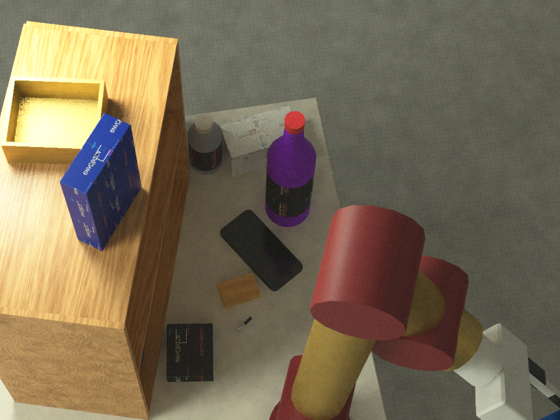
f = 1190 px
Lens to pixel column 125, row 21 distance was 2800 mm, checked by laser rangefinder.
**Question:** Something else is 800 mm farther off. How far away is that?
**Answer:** 3600 mm

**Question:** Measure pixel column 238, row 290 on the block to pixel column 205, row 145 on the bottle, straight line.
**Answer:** About 217 mm

